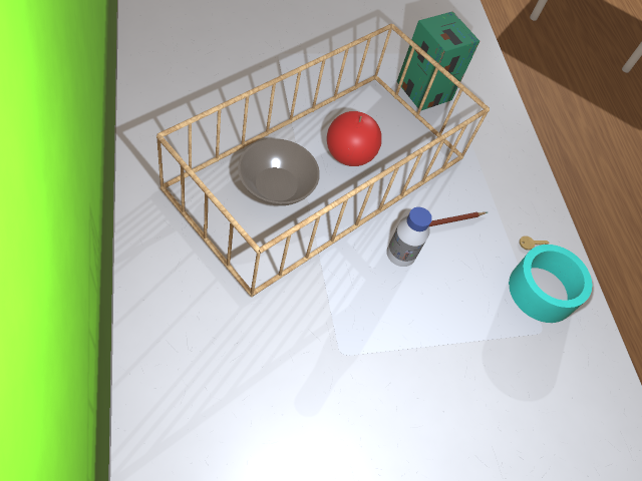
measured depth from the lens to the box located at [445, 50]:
38 in.
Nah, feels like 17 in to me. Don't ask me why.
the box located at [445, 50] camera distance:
38 in.
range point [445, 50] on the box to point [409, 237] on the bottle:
12 in.
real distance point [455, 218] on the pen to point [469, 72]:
13 in.
